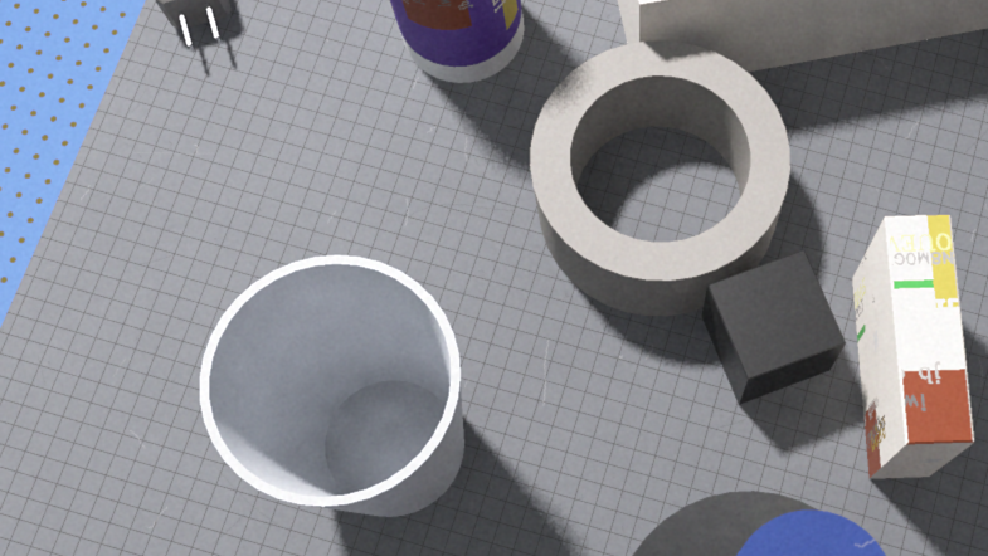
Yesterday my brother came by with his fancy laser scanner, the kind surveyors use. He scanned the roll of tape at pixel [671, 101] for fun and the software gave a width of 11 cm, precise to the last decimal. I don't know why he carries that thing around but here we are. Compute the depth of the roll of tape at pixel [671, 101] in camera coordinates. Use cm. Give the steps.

Physical size ≈ 11.0 cm (your figure)
Edge pixels: (533, 177), (788, 177)
Size in the image = 788 − 533 = 255 px
Focal length ≈ 1230 px
Depth = focal length × physical size / size in the image = 1230 × 11.0 / 255 = 53.1 cm
